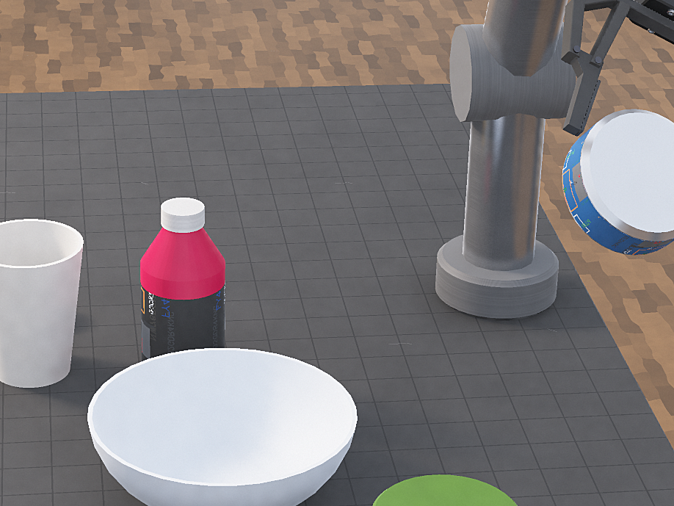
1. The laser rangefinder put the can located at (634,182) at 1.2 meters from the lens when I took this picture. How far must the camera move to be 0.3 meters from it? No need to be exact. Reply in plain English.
Going by the figure you gave, it's 0.9 meters.
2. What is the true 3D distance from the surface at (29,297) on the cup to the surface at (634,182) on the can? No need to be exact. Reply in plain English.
0.4 meters
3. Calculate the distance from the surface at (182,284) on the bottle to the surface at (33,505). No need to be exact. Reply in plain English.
It comes to 0.2 meters.
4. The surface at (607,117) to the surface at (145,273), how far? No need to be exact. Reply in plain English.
I get 0.4 meters.
